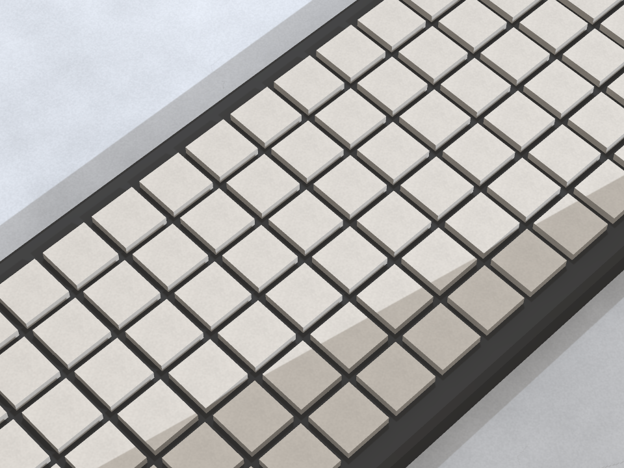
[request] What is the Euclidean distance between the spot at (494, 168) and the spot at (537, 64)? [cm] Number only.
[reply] 5
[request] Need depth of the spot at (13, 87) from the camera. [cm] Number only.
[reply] 55
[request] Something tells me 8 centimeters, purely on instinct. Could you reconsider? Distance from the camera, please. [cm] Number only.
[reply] 55
